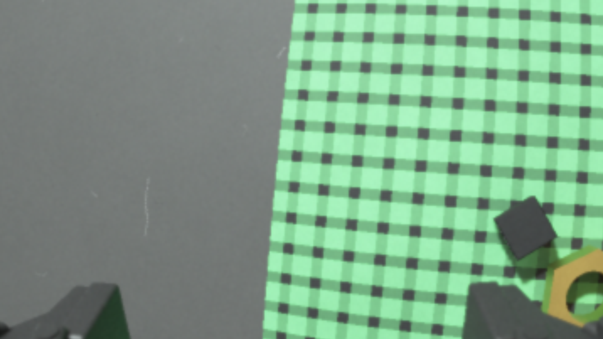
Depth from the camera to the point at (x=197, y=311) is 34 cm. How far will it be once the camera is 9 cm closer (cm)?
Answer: 25 cm
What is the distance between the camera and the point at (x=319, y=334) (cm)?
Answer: 31.1 cm
